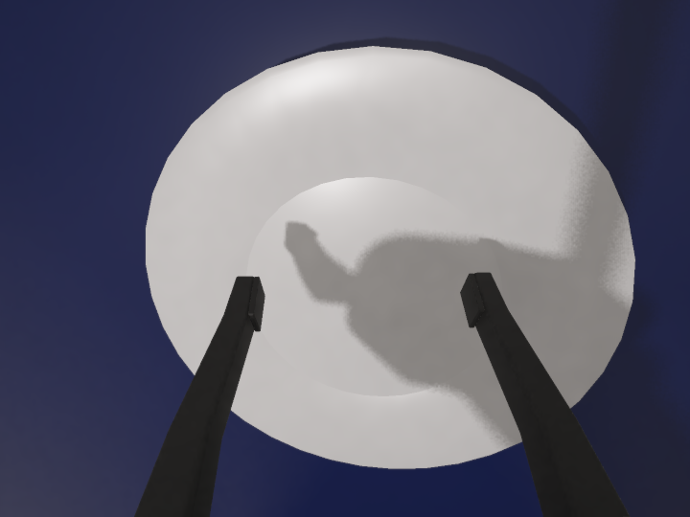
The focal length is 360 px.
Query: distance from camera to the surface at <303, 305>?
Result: 19.2 cm
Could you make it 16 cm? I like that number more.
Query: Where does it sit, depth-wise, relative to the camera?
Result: 19.2 cm
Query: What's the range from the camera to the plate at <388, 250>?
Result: 17 cm
